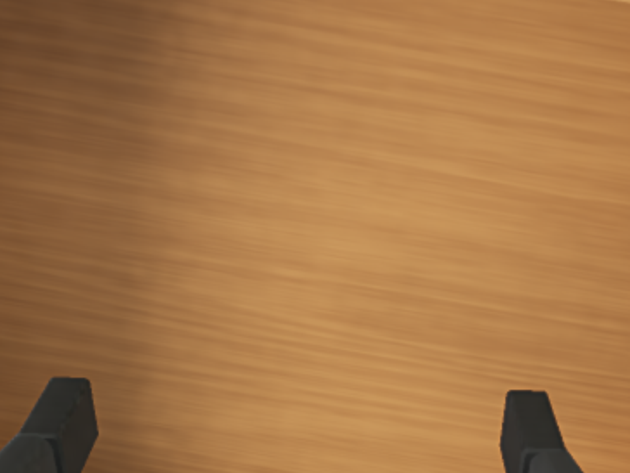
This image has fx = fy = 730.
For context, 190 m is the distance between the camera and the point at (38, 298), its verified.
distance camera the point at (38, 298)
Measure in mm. It looks closer to 190 millimetres, so I'd double-check that 190 m.
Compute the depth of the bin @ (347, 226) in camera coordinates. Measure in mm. approx. 172 millimetres
